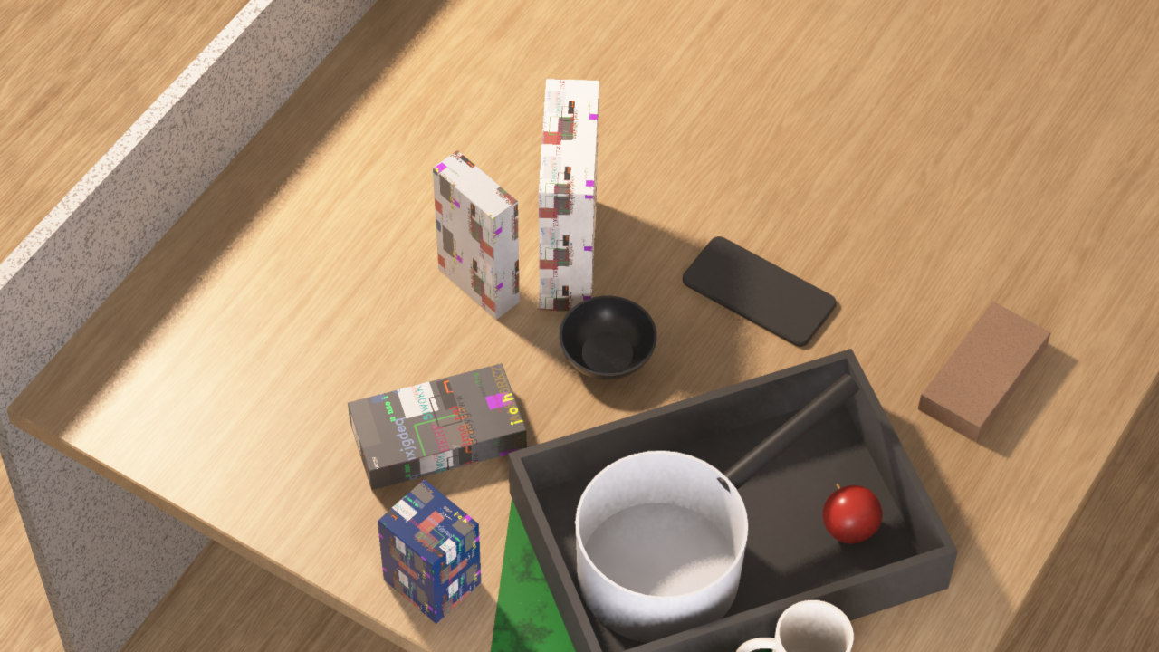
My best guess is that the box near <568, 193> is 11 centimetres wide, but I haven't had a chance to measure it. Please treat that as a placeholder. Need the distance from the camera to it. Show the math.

Physical span ≈ 5.8 cm
Opposite edges: (539, 194), (596, 196)
Span in the image = √((596 - 539)² + (196 - 194)²) = 57 px
Focal length ≈ 2560 px
Depth = focal length × physical span / span in the image = 2560 × 5.8 / 57 = 260.5 cm
